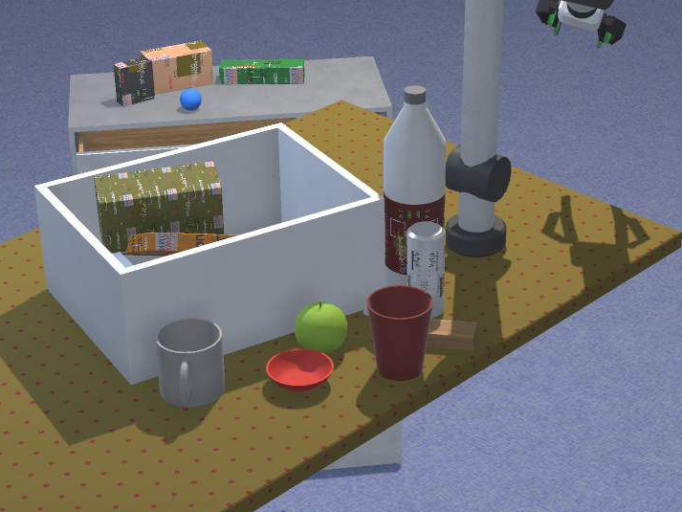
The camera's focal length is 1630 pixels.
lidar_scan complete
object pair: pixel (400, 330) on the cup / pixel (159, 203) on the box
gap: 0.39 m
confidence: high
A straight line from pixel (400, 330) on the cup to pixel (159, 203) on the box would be 0.39 m long.
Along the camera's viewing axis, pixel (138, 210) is 2.24 m out.
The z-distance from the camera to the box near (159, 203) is 2.24 m.
